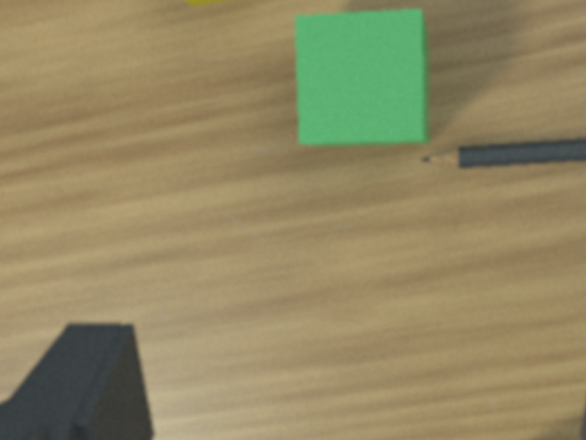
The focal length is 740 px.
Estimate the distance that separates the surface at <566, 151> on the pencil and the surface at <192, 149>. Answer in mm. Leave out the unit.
177
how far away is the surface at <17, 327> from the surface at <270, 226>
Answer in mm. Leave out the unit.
147
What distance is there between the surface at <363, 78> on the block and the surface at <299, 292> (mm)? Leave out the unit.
116
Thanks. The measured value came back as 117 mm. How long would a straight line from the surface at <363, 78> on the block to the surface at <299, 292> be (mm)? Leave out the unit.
117
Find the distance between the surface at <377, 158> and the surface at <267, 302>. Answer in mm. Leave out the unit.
90
